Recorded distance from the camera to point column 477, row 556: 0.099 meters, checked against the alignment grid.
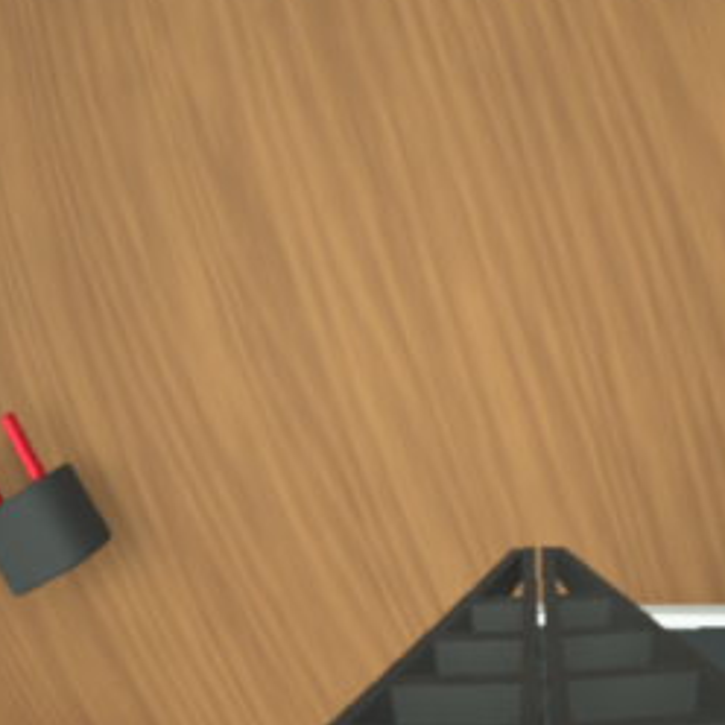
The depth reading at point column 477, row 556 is 0.099 meters.
